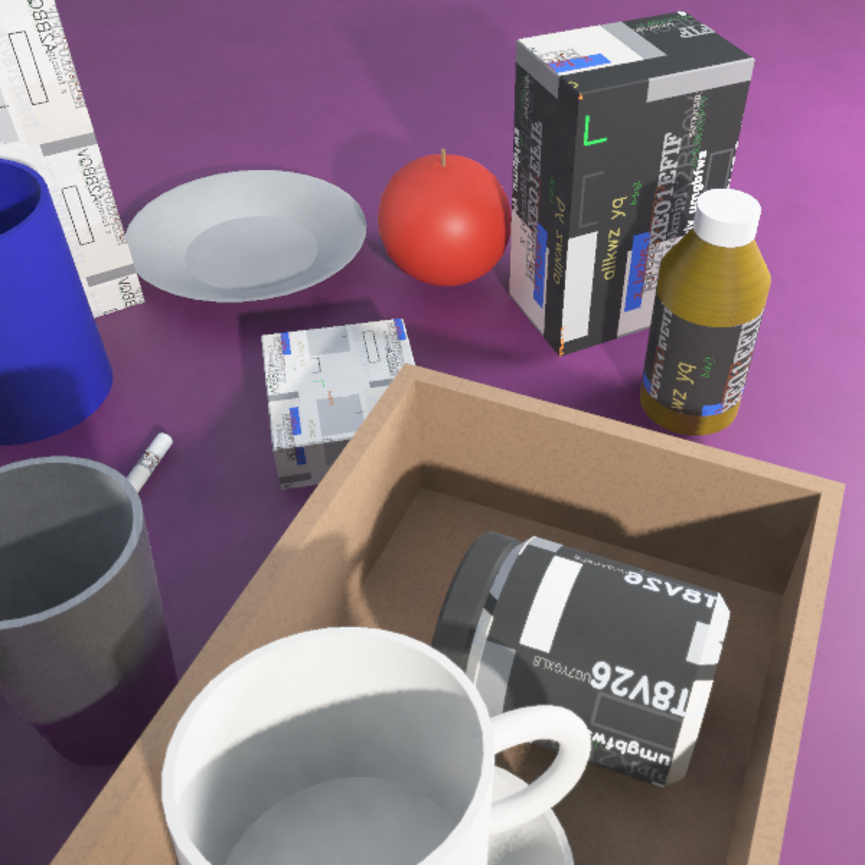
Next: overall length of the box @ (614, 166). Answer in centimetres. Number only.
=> 17.2
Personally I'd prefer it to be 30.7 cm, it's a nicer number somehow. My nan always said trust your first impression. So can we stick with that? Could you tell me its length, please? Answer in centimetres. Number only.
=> 17.2
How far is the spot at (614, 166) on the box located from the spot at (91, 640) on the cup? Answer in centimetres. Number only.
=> 32.2
